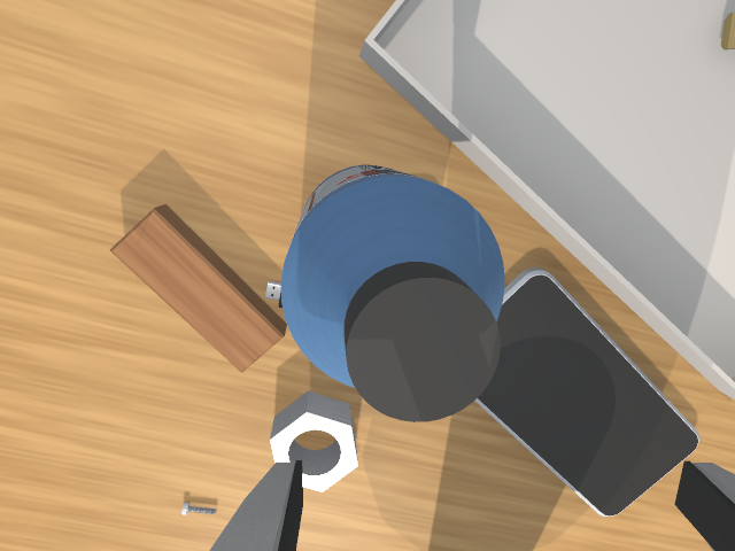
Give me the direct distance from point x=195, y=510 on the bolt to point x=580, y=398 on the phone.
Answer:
20.6 centimetres
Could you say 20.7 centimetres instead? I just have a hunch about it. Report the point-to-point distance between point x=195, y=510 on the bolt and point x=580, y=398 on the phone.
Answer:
20.6 centimetres
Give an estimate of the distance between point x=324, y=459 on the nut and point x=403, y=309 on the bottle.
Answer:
17.6 centimetres
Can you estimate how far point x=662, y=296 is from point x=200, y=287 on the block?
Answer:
22.2 centimetres
